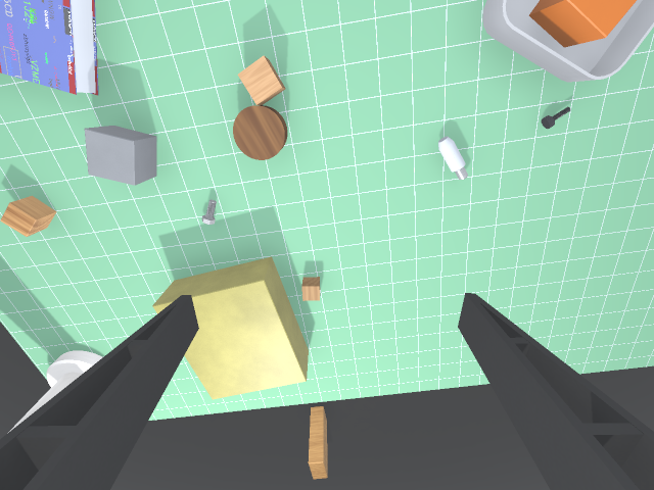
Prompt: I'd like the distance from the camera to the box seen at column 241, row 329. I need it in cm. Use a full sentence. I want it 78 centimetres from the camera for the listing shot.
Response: In camera coordinates, the box seen at column 241, row 329 has a depth of 34 centimetres.

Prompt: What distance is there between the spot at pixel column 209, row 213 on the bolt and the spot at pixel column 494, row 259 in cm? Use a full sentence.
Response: The spot at pixel column 209, row 213 on the bolt and the spot at pixel column 494, row 259 are 34 centimetres apart.

